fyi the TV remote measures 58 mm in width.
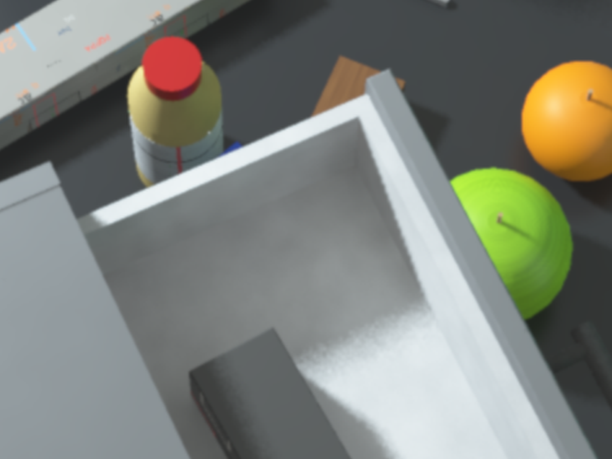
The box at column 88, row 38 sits 1385 mm from the camera.
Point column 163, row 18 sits 1389 mm from the camera.
